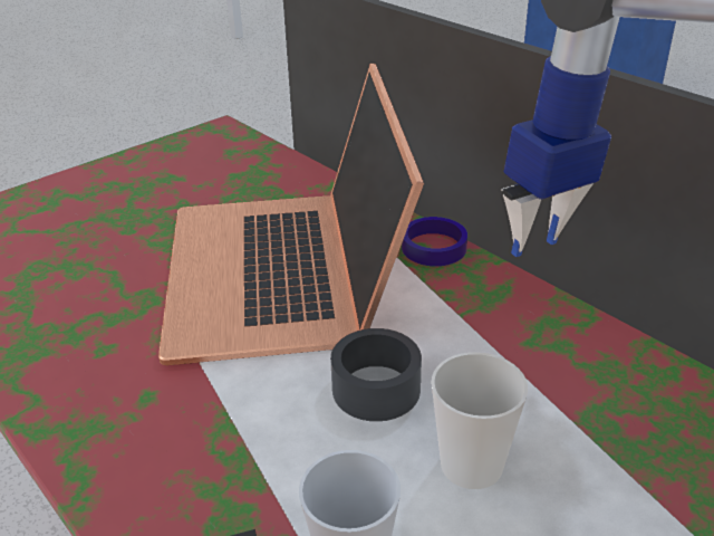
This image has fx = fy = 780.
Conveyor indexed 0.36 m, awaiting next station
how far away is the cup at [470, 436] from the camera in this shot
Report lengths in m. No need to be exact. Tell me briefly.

Close to 0.7 m.

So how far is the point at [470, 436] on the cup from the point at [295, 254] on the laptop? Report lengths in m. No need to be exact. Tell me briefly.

It's about 0.45 m.

